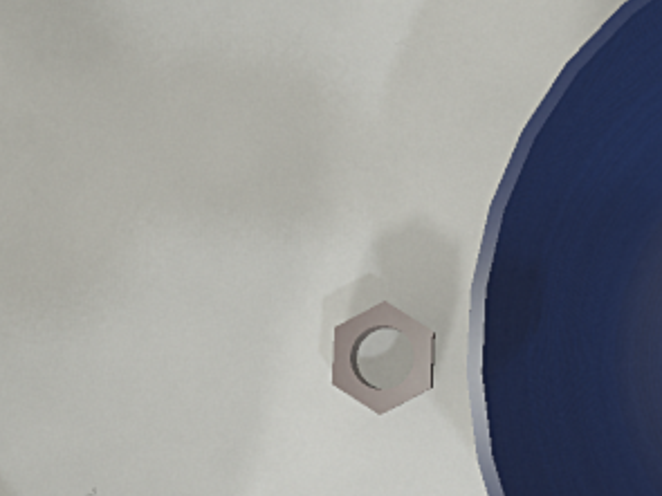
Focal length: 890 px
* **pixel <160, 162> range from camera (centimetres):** 26.3
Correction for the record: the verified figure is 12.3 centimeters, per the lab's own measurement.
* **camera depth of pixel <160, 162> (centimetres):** 12.3
